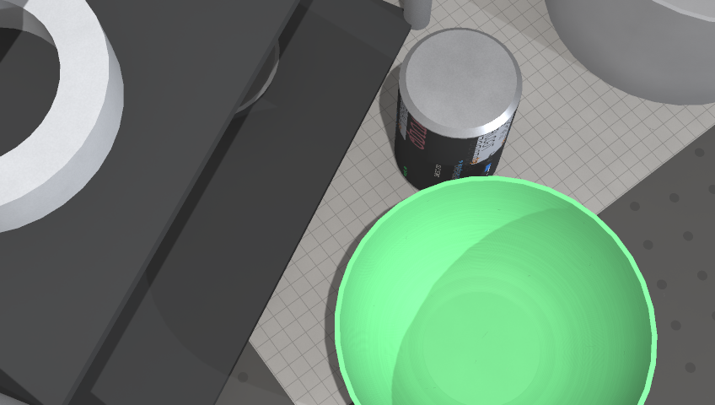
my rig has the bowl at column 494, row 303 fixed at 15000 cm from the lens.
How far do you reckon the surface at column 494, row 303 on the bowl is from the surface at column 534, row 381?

5.7 cm

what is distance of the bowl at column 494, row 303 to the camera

That 15000 cm doesn't fit this picture. I'd estimate 61.4 cm.

